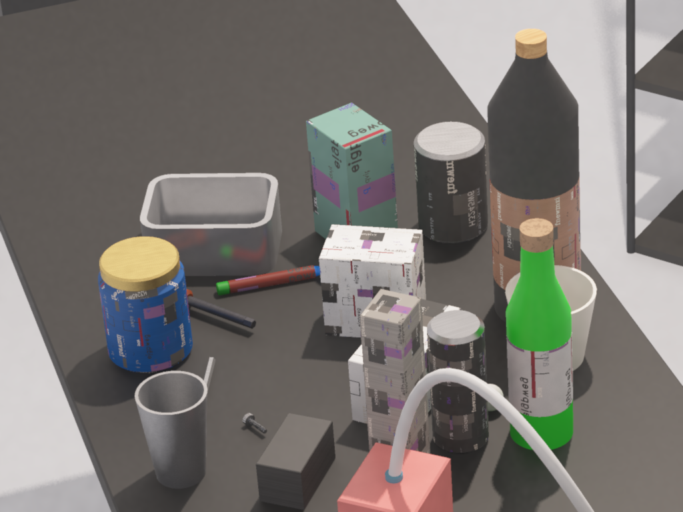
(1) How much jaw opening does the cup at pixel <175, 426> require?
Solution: Roughly 0.06m.
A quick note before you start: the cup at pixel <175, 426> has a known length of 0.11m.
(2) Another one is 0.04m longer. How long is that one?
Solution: 0.15m.
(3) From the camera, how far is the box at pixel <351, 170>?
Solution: Roughly 2.69m.
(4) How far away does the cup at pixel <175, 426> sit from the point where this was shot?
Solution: Roughly 2.4m.
